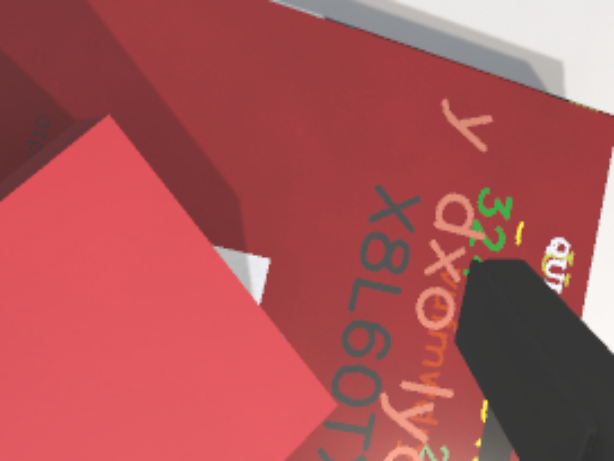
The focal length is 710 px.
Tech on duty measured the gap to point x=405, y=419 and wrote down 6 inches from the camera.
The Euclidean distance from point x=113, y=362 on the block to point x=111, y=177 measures 1 inch.
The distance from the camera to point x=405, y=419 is 6 inches.
